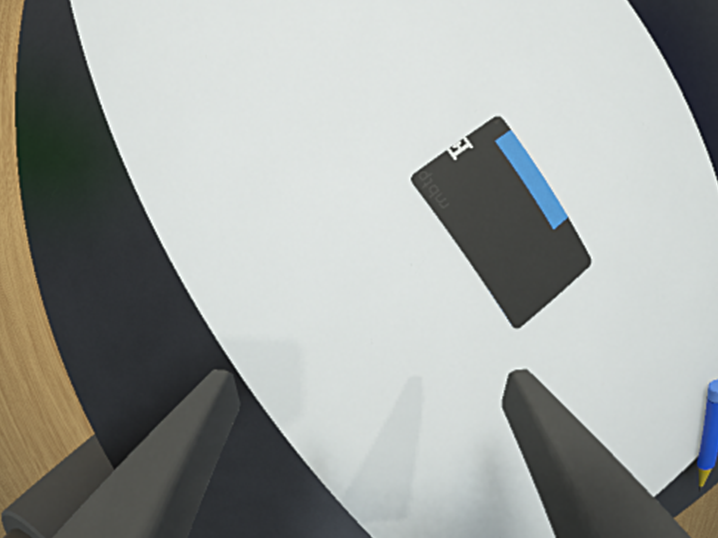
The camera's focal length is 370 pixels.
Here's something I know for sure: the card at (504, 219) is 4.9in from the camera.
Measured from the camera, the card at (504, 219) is 4.9in away.
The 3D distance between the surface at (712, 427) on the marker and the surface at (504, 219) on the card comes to 7.4in.
